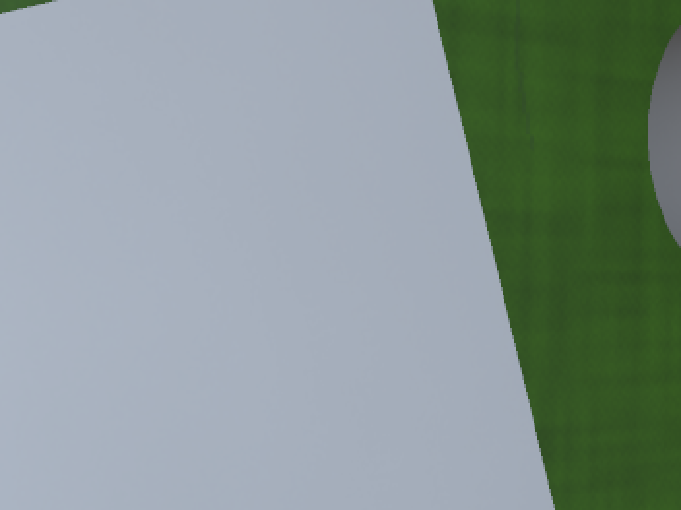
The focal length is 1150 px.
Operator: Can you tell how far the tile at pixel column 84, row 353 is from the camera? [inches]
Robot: 4.9
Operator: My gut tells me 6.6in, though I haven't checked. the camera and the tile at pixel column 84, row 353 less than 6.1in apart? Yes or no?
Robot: yes
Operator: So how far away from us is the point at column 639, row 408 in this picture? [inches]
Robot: 7.4
